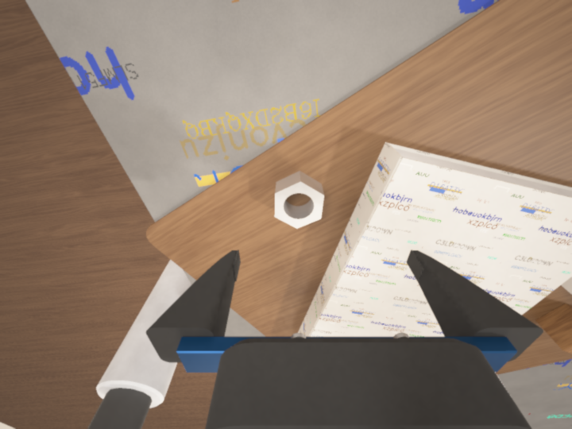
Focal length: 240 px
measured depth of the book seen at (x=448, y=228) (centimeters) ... 16
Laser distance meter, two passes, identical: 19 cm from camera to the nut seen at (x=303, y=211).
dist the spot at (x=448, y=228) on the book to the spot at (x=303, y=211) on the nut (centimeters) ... 10
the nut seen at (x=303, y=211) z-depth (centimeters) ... 19
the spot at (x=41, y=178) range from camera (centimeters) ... 128
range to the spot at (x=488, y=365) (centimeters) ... 8
